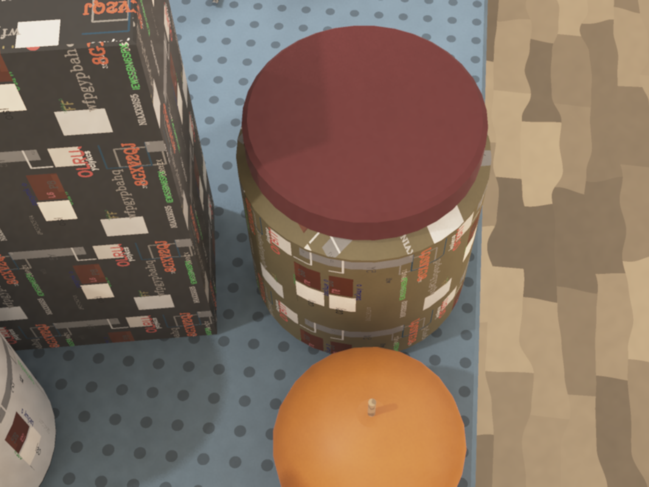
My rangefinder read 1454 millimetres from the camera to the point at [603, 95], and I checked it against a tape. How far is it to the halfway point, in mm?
727 millimetres
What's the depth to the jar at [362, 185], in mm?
296 millimetres
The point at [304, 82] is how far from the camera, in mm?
318 millimetres
